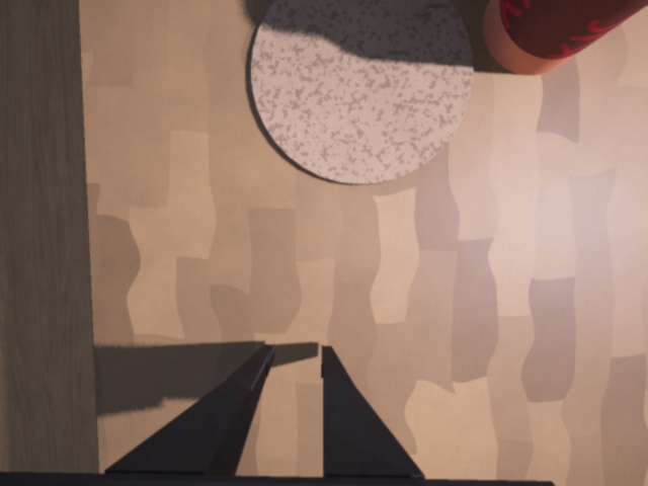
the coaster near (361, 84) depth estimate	15.1 cm
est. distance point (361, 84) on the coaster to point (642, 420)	21.3 cm
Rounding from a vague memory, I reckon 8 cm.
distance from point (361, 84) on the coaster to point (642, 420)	21.3 cm
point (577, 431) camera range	16.3 cm
